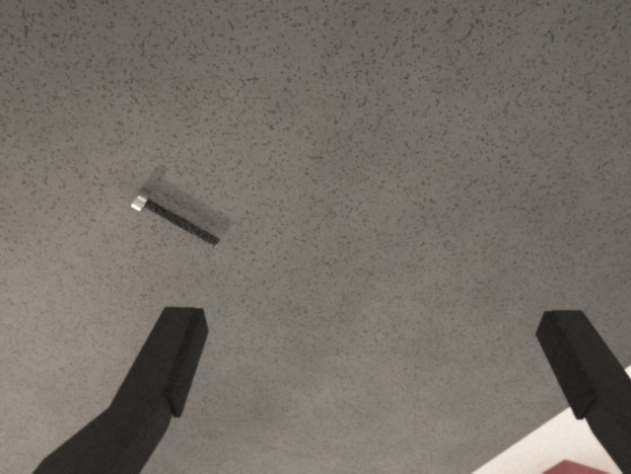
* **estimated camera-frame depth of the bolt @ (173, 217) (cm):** 21.3
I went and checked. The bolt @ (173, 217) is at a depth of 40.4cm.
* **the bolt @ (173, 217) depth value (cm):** 40.4
